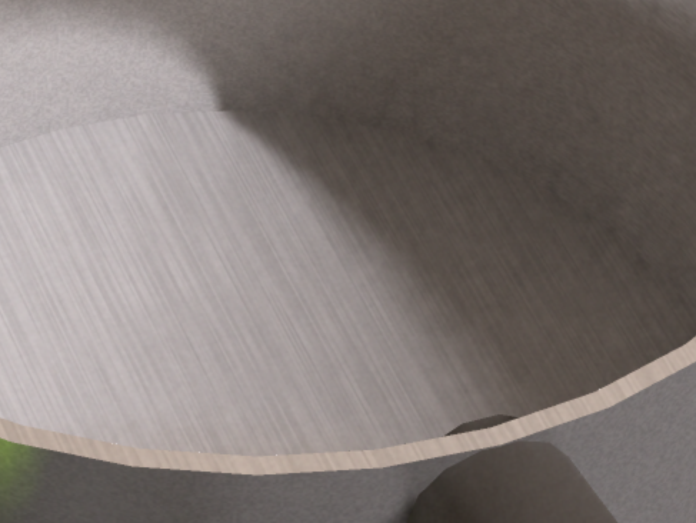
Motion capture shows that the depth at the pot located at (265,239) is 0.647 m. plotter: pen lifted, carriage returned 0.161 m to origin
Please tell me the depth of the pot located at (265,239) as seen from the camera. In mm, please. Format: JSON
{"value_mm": 647}
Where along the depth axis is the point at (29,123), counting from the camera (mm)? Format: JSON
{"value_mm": 659}
